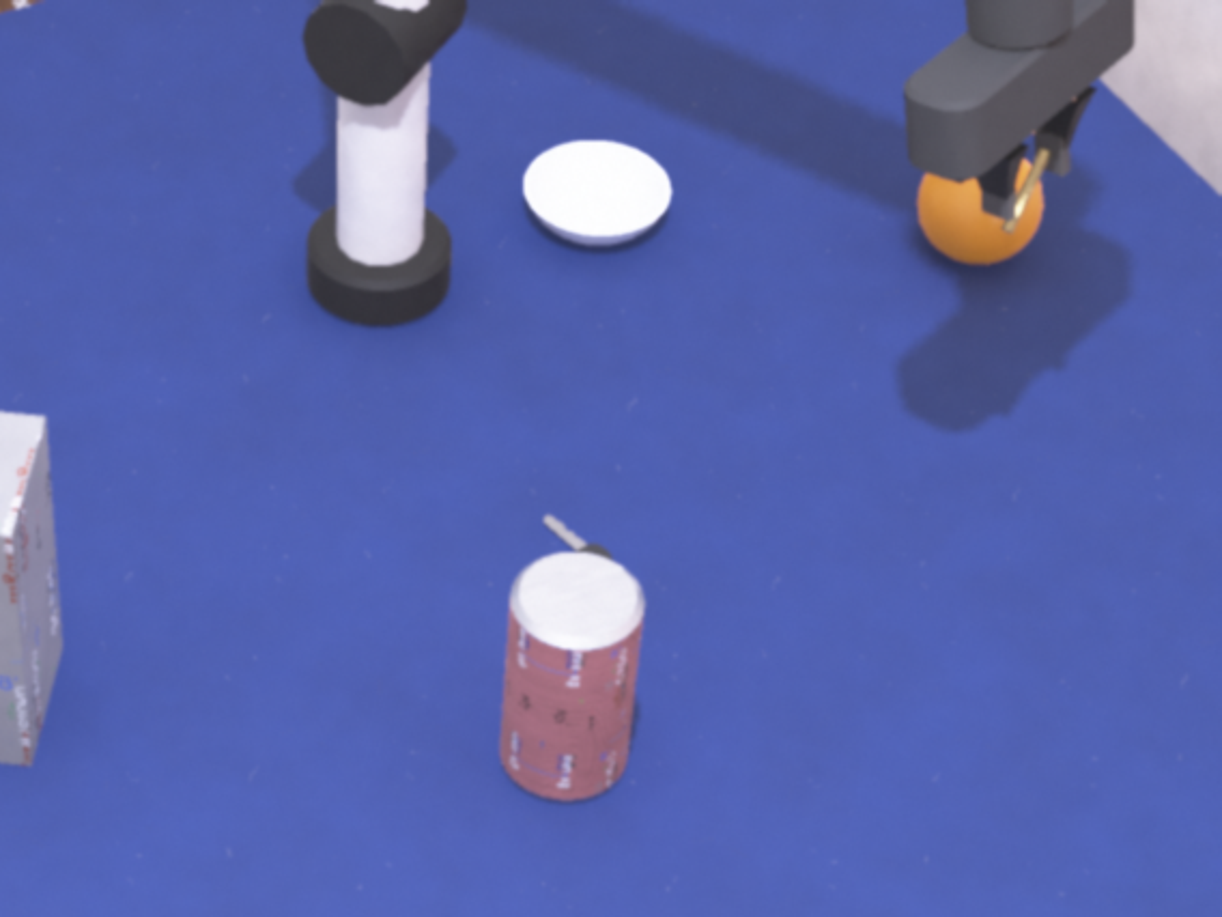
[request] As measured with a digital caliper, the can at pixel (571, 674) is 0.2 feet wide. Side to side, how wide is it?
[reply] 0.2 feet.
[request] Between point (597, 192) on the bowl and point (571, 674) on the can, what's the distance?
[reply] 1.6 feet.
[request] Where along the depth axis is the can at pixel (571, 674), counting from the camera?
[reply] 5.1 feet.
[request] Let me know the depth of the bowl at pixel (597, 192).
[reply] 6.4 feet.
